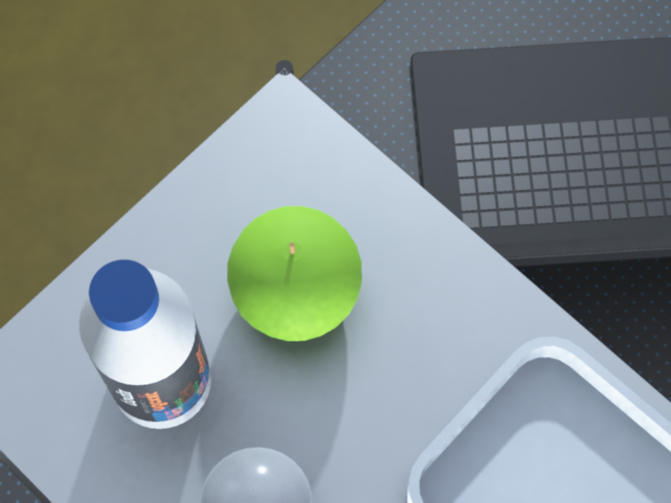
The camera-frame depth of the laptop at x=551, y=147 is 1548 mm.
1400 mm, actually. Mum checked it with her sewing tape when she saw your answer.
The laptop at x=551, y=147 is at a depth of 1400 mm.
